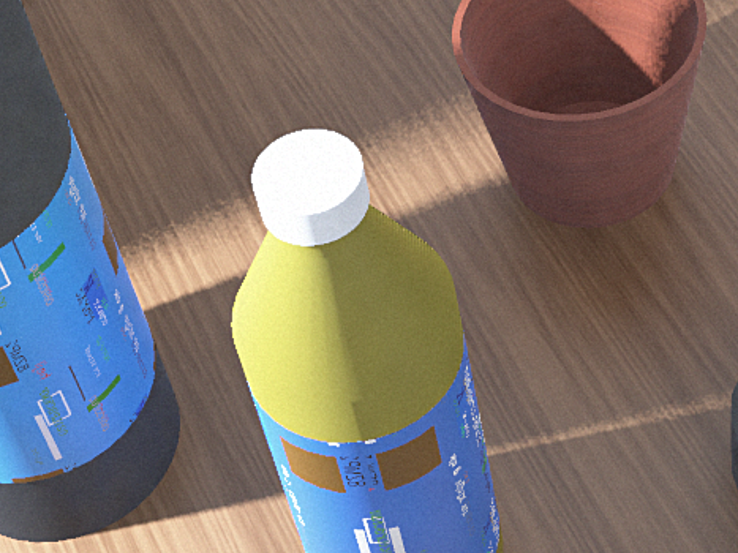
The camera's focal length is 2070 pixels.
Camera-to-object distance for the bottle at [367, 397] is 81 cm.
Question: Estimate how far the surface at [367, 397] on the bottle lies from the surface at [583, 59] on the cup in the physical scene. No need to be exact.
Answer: 38 cm

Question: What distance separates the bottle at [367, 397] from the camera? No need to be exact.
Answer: 81 cm

